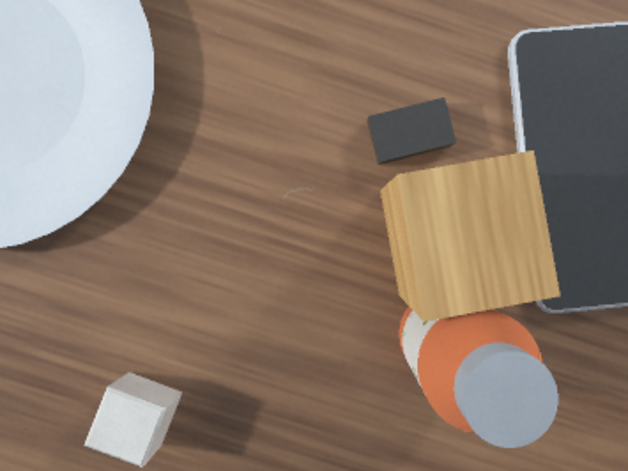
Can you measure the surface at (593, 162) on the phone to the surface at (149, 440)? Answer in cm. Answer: Approximately 24.9 cm
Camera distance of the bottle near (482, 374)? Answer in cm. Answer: Approximately 16.7 cm
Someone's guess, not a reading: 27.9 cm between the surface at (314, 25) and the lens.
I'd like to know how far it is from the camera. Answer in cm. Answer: Approximately 27.8 cm
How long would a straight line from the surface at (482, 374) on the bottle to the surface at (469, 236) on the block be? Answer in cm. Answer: Approximately 5.1 cm
